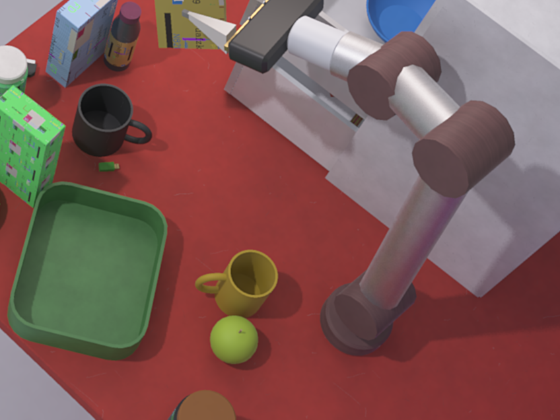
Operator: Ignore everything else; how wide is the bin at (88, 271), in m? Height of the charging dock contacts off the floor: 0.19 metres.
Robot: 0.19 metres
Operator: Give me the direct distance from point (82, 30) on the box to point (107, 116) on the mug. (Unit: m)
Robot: Just about 0.16 metres.
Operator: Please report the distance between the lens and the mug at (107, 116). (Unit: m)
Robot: The camera is 1.73 metres from the mug at (107, 116).
